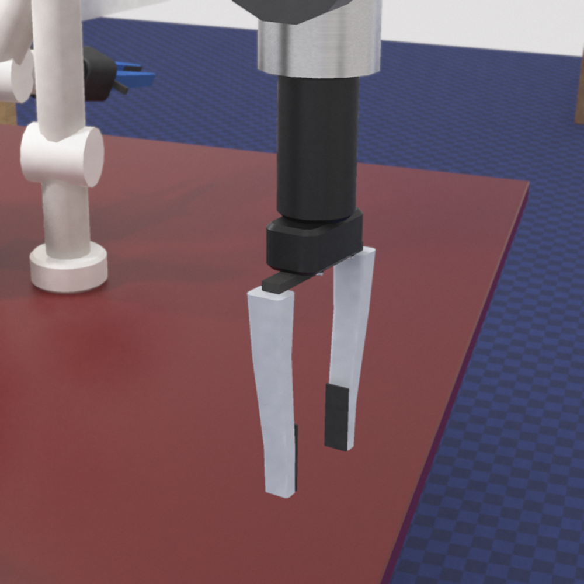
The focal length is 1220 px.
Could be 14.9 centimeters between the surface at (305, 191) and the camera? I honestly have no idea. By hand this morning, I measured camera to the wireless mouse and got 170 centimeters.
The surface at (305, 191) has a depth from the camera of 63 centimeters.
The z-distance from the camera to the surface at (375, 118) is 437.9 centimeters.
